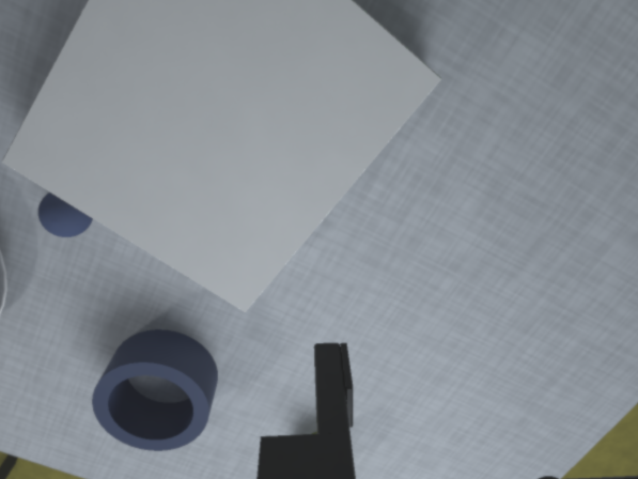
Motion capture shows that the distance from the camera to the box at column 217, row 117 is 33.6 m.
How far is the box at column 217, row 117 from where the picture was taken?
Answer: About 33.6 cm, going by the photo. Is 33.6 m a typo?
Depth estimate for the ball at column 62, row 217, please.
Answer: approx. 37.8 cm
